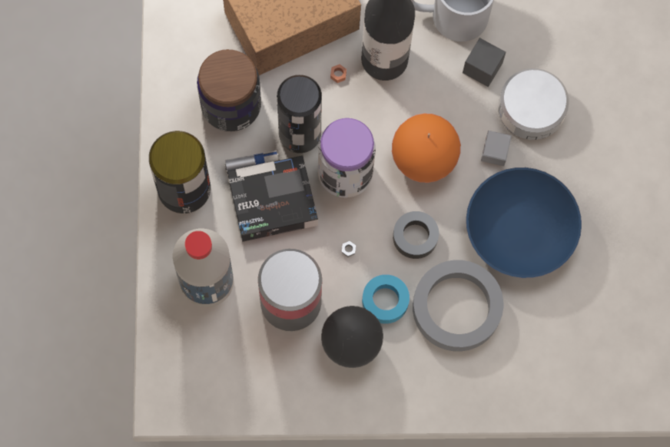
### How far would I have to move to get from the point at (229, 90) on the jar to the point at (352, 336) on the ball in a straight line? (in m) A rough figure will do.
0.3 m

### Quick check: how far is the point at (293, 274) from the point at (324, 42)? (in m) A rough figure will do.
0.3 m

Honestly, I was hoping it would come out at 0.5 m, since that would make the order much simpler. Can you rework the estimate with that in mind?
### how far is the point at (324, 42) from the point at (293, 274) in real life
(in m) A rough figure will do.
0.3 m

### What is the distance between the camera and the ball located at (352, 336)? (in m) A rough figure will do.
1.9 m

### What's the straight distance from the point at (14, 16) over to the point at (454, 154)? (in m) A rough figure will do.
1.1 m

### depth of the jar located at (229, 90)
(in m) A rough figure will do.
1.9 m

